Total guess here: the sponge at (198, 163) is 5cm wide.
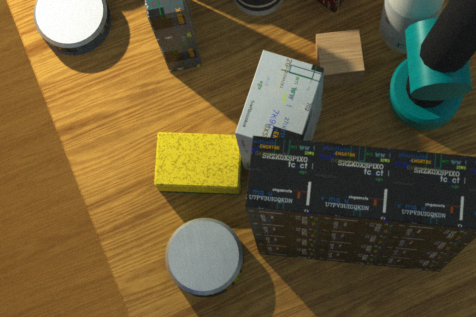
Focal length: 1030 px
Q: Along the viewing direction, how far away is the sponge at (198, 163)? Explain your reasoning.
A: Real size ≈ 6.6 cm
Endpoints: (197, 193), (199, 134)
Size in pixels = sqrt((199 - 197)^2 + (193 - 134)^2) = 59 px
Distance = focal length * real size / size in pixels = 1030 * 6.6 / 59 = 115.2 cm
